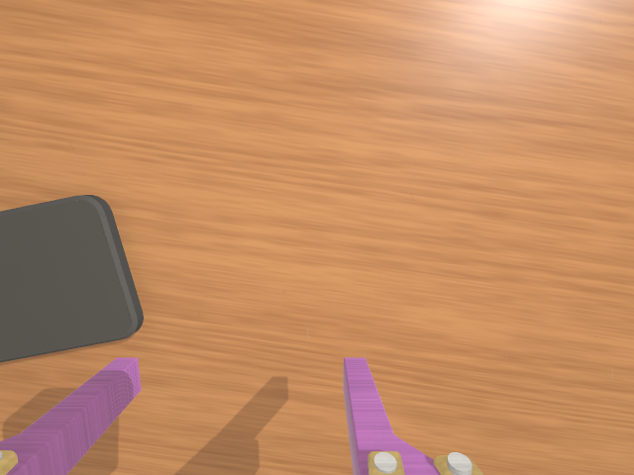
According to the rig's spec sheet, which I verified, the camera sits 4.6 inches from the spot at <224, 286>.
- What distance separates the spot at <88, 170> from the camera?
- 4.3 inches.
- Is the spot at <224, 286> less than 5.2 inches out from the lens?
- Yes.
